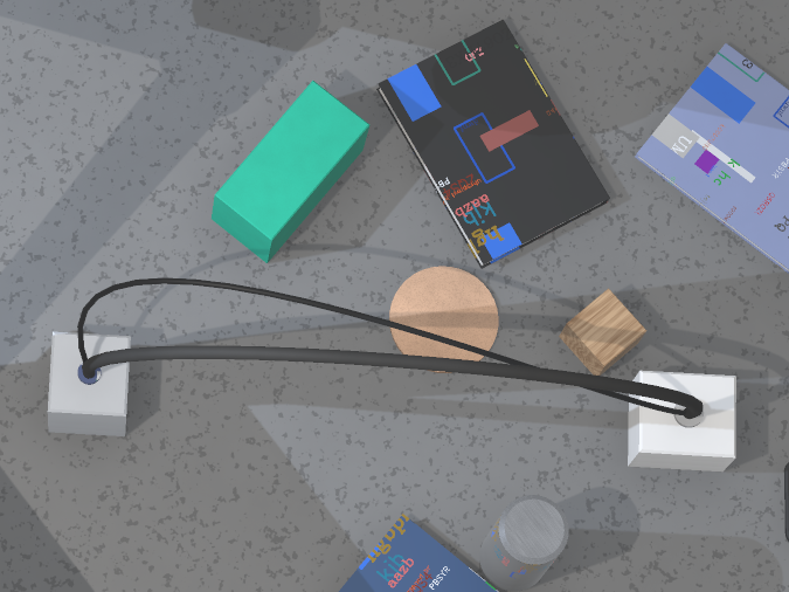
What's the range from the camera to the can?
about 8.3 ft
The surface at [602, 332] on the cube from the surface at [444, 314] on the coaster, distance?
about 0.4 ft
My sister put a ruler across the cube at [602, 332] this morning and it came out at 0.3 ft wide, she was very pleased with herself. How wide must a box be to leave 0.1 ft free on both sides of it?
0.5 ft
